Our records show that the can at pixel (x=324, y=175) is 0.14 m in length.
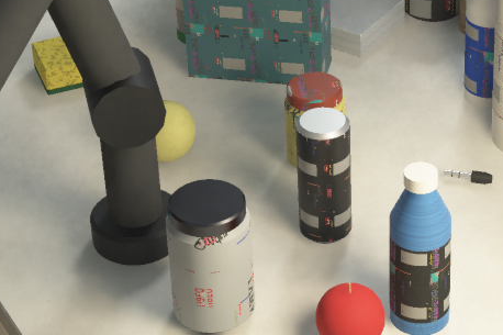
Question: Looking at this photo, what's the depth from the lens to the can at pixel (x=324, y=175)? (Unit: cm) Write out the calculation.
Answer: Actual size ≈ 14.0 cm (given)
Opposite edges: (322, 108), (325, 243)
Apparent size = √((325 - 322)² + (243 - 108)²) = 135 px
Focal length ≈ 1550 px
Depth = focal length · actual size / apparent size = 1550 · 14.0 / 135 = 160.7 cm
